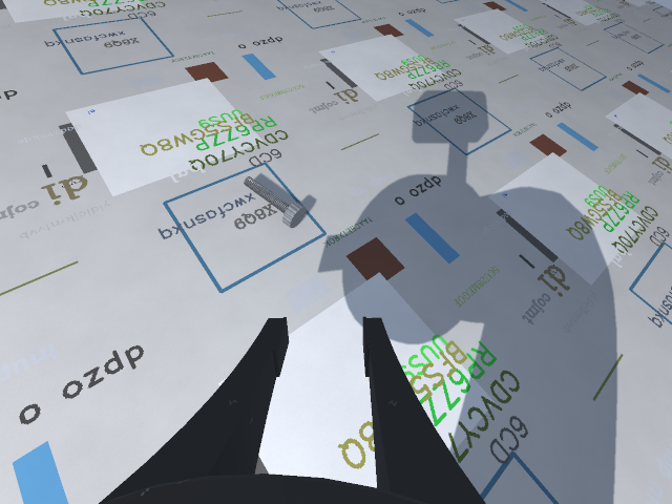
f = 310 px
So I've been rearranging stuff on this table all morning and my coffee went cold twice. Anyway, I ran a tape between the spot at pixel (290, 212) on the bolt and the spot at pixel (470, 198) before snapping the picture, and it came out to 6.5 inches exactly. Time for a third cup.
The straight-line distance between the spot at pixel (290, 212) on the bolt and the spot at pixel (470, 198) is 6.5 inches.
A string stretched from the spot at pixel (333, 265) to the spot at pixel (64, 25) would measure 15 inches.
